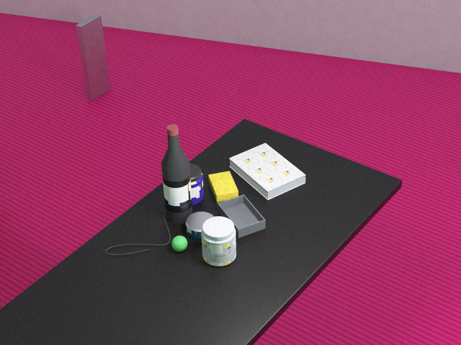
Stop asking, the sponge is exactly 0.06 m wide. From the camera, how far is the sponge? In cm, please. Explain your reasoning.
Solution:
Actual size ~ 6.0 cm (given)
Edges: (211, 190), (233, 181)
Size in the image = sqrt((233 - 211)**2 + (190 - 181)**2) = 24 px
Focal length ~ 830 px
Distance = focal length * actual size / size in the image = 830 * 6.0 / 24 = 207.5 cm
